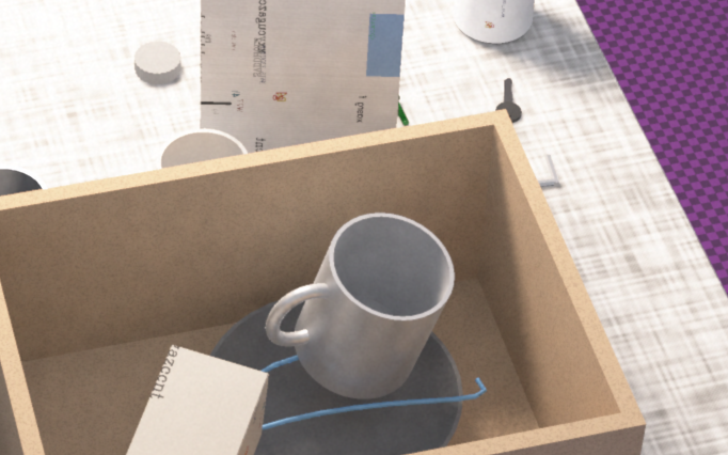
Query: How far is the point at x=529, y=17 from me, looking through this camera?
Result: 234 cm
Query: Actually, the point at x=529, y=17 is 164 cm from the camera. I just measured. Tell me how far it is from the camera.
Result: 164 cm
